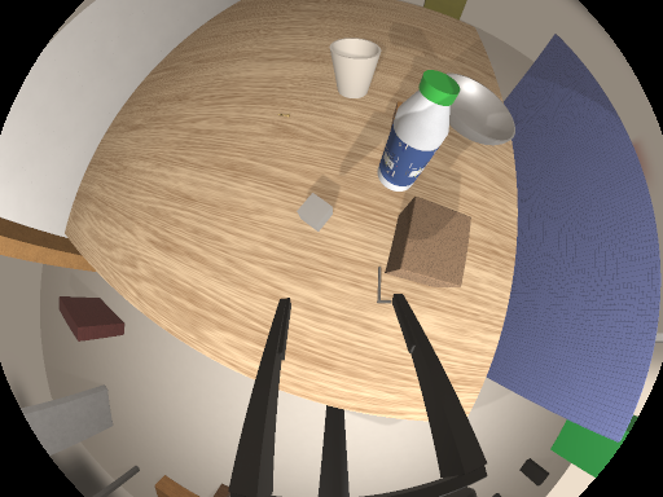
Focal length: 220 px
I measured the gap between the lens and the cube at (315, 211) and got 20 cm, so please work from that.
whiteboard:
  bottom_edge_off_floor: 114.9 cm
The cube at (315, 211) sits 20 cm from the camera.
